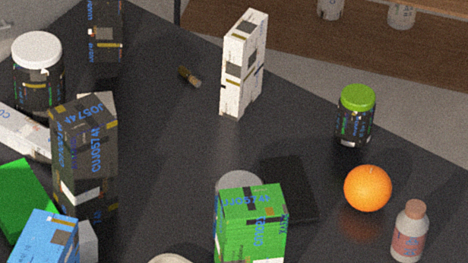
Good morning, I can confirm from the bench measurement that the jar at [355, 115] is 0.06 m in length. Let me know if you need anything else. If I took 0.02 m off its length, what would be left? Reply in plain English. Going by the figure you gave, it's 0.04 m.
